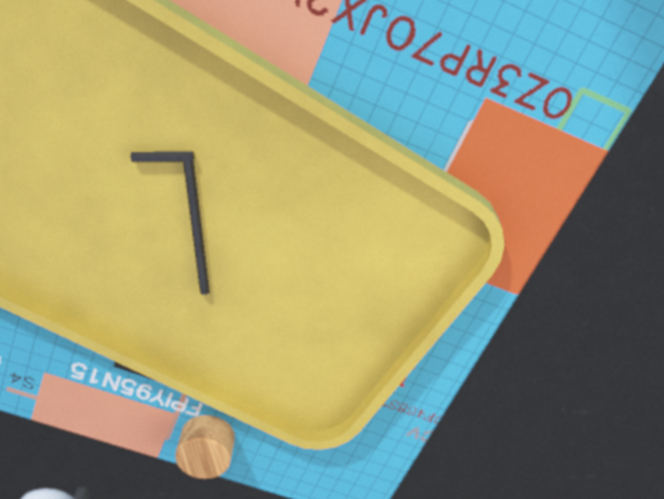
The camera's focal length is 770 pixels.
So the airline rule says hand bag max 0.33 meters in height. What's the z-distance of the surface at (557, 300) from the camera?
1.2 meters
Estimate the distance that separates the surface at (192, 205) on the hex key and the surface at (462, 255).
0.132 meters
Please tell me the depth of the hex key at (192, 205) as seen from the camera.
0.364 meters
